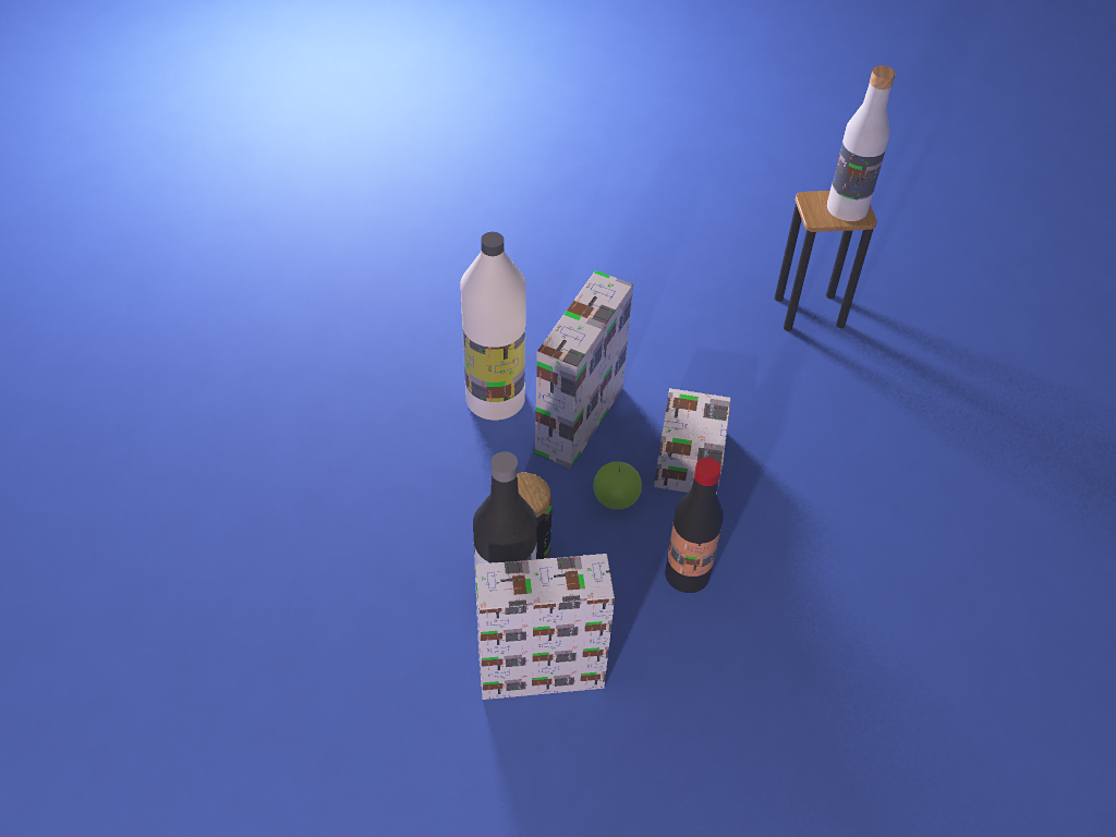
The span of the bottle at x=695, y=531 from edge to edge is 6 centimeters.
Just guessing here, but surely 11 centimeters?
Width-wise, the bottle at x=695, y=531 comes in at 6 centimeters.
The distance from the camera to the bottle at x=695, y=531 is 150 centimeters.
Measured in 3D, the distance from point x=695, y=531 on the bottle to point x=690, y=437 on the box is 21 centimeters.
